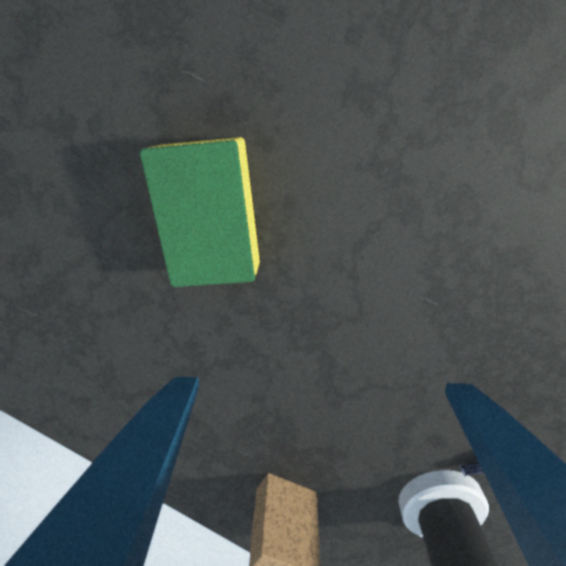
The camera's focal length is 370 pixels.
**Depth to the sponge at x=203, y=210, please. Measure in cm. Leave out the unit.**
25

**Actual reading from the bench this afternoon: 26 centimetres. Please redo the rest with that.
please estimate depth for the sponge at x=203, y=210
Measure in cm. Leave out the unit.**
26

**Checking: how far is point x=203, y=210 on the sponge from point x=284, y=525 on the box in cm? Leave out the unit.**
32.7

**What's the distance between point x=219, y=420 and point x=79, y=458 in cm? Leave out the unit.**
154.4

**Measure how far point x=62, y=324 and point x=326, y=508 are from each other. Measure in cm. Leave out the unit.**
36.3

